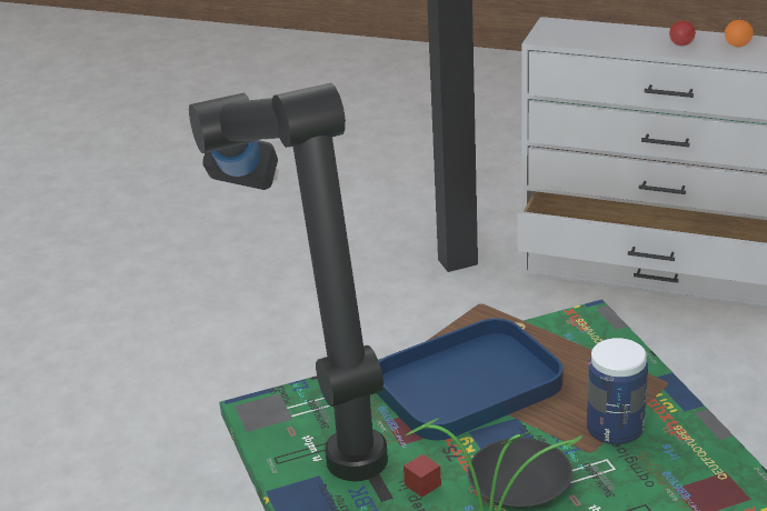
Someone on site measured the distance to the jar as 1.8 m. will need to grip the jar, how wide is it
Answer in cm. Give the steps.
Depth ≈ 180.0 cm (as stated)
Opposite edges: (588, 390), (646, 392)
Size in pixels = √((646 - 588)² + (392 - 390)²) = 58 px
Focal length ≈ 1320 px
Physical size = depth · size in pixels / focal length = 180.0 · 58 / 1320 = 7.9 cm
